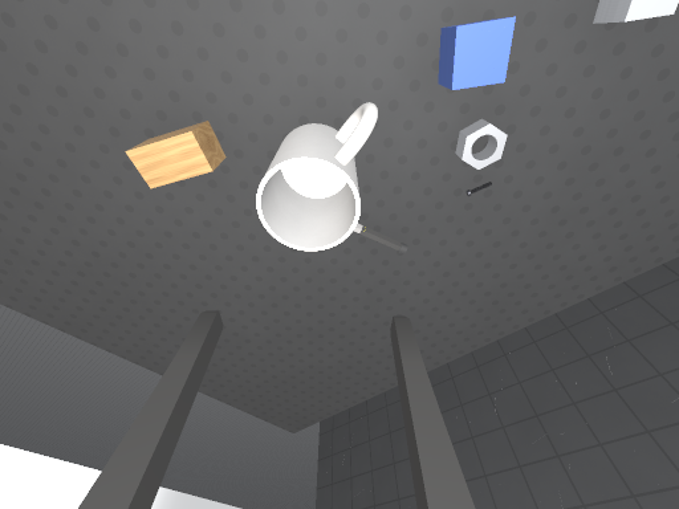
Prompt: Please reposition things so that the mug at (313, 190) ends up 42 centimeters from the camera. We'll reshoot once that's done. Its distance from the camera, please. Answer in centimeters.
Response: The depth is 27.6 cm.

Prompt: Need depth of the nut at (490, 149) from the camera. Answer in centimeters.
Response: It's about 25 cm away.

